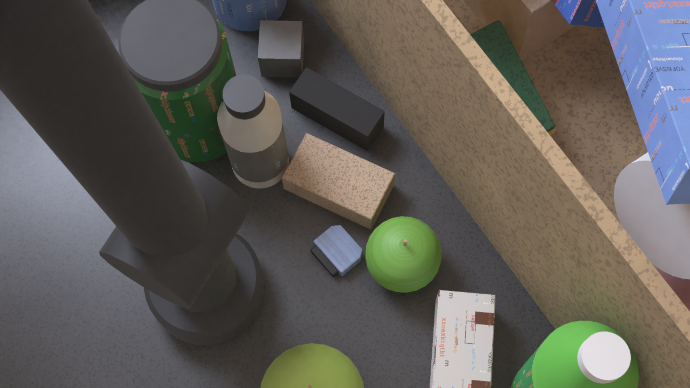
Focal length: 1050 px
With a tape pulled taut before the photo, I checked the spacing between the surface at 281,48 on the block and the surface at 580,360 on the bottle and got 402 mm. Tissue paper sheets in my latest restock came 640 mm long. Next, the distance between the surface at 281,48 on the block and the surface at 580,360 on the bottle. 402 mm
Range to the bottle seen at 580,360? roughly 682 mm
